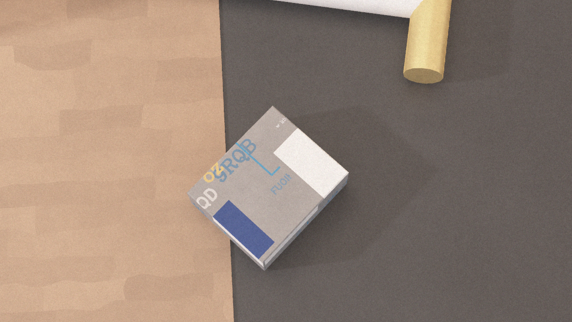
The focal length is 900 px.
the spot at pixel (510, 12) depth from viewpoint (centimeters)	64
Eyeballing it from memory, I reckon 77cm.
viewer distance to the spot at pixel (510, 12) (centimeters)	64
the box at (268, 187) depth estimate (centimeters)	57
